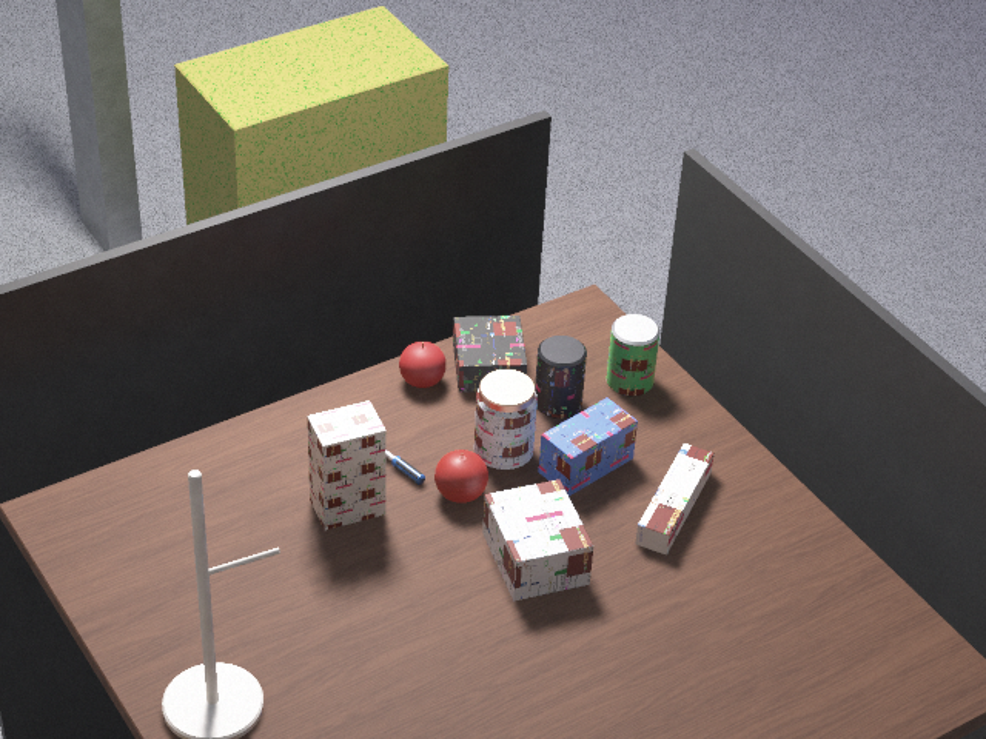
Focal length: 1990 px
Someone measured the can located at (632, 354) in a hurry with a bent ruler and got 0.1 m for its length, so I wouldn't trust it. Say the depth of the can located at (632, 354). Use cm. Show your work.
True size: about 12.6 cm
Opposite edges: (628, 395), (637, 314)
Size in pixels = sqrt((637 - 628)^2 + (395 - 314)^2) = 81 px
Depth = focal length * true size / size in pixels = 1990 * 12.6 / 81 = 309.6 cm
